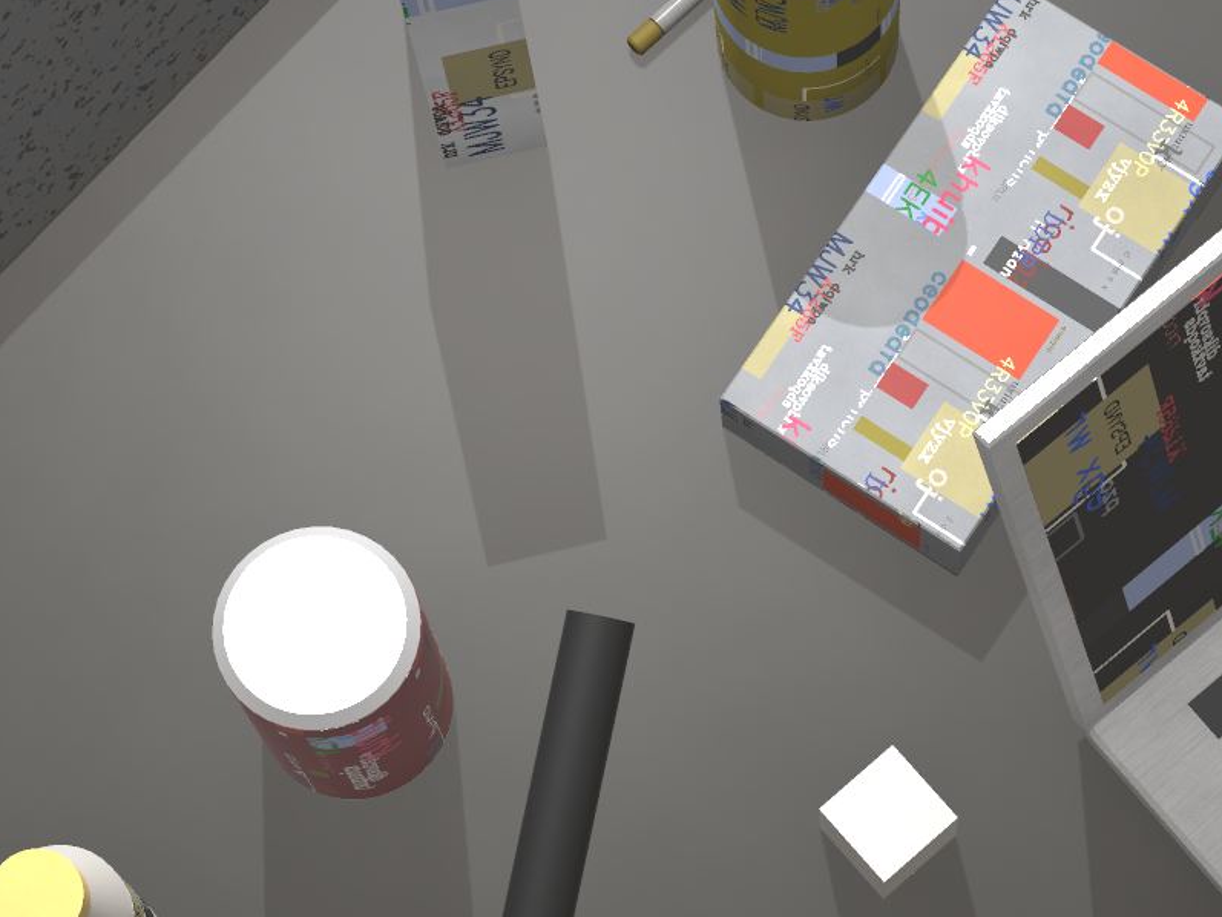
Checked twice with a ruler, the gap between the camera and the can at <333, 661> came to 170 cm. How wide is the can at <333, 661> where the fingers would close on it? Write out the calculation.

Distance: about 170.0 cm (as stated)
Endpoints: (246, 712), (423, 614)
Apparent span = sqrt((423 - 246)^2 + (712 - 614)^2) = 202 px
Focal length: about 4220 px
Actual span = distance * apparent span / focal length = 170.0 * 202 / 4220 = 8.1 cm
